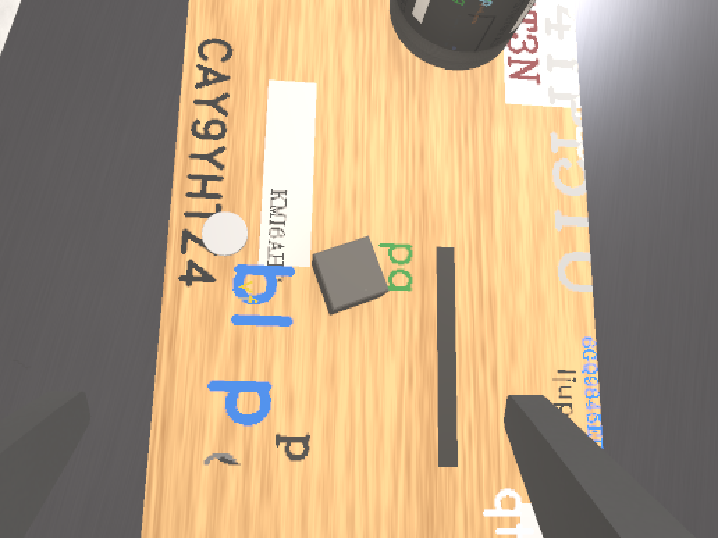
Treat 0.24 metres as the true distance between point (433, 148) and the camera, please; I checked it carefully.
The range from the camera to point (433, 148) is 0.24 metres.
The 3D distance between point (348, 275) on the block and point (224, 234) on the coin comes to 0.06 metres.
